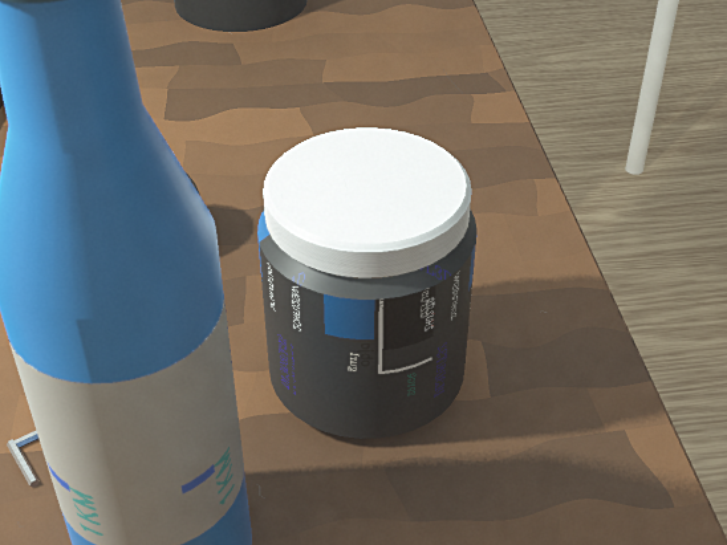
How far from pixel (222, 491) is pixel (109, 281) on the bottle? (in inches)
3.8 inches
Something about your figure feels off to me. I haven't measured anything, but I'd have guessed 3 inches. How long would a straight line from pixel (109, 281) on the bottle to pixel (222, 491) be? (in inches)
3.8 inches
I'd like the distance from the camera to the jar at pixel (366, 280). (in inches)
13.8 inches
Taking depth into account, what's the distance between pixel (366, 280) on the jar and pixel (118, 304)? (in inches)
4.5 inches
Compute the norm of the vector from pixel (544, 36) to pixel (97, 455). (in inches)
72.9 inches
